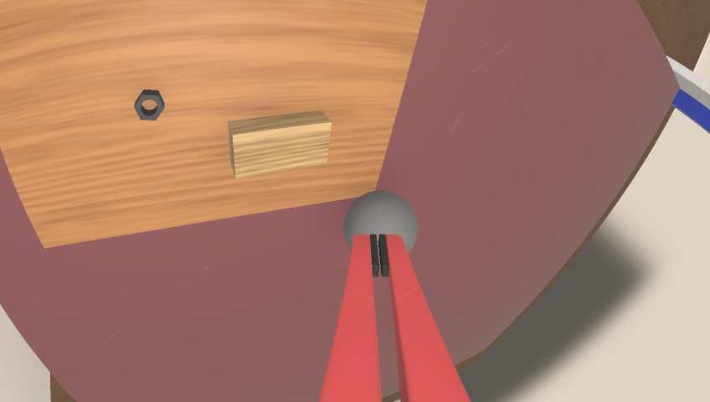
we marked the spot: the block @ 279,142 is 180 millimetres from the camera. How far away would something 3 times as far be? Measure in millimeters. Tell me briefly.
Going by the figure you gave, it's 540 millimetres.

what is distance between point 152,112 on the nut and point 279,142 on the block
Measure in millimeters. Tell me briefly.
68 millimetres

